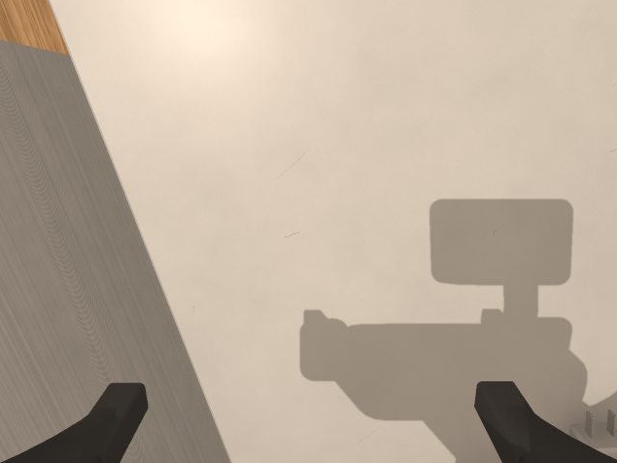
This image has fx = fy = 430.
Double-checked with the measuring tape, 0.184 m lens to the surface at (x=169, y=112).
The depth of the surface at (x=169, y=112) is 0.184 m.
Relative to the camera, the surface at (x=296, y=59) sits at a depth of 0.177 m.
